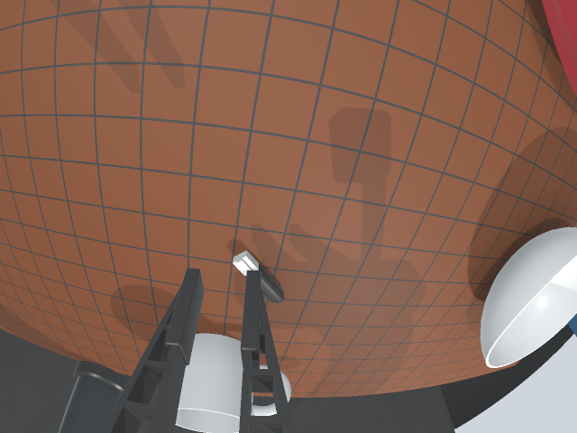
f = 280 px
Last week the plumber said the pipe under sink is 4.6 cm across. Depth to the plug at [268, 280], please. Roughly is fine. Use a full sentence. Seen from the camera, the plug at [268, 280] lies at a depth of 20 cm.
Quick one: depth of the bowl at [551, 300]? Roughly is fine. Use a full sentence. The depth of the bowl at [551, 300] is 23 cm.
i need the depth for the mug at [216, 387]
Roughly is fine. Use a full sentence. The z-distance from the camera to the mug at [216, 387] is 20 cm.
